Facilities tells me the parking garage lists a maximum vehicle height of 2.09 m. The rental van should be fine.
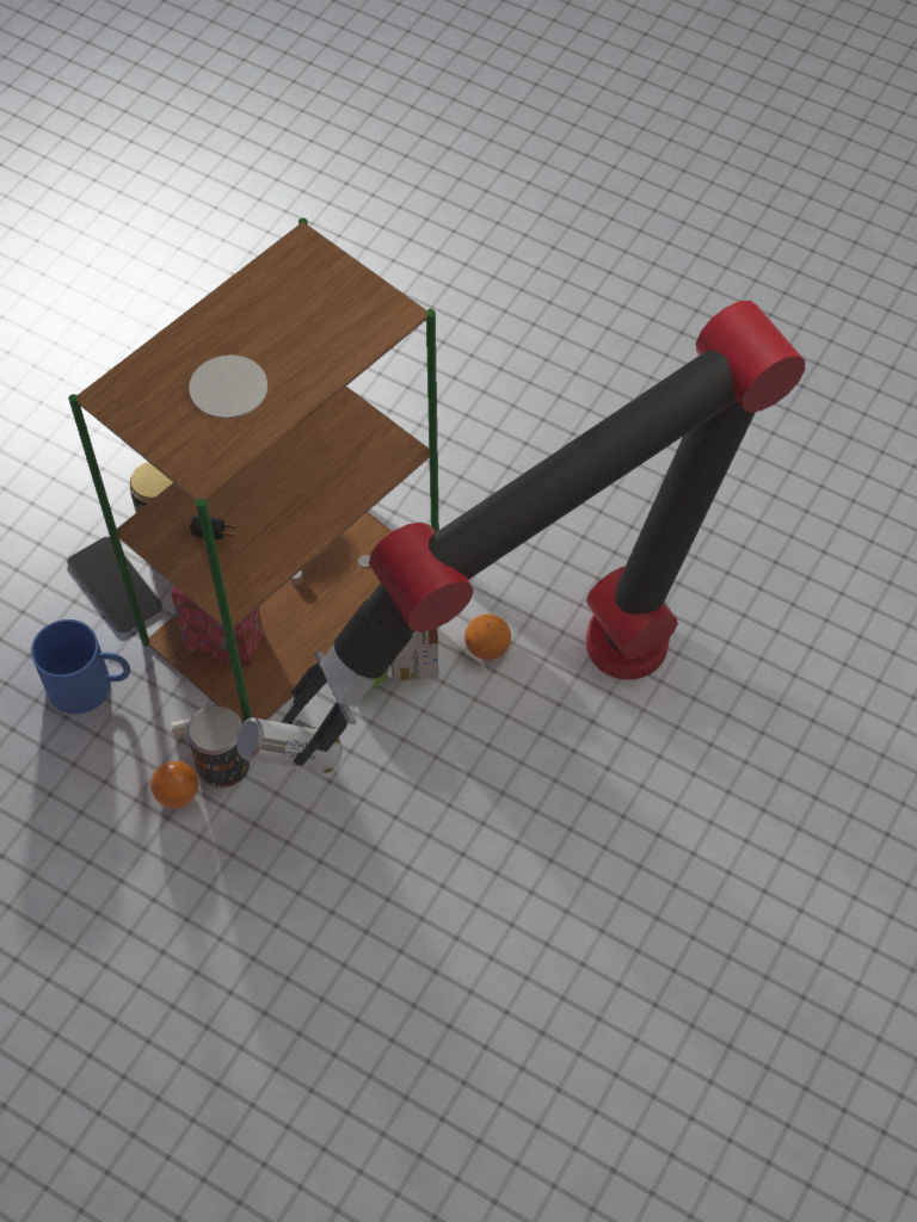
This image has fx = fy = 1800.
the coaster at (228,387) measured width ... 0.09 m
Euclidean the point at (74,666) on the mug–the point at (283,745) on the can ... 0.47 m
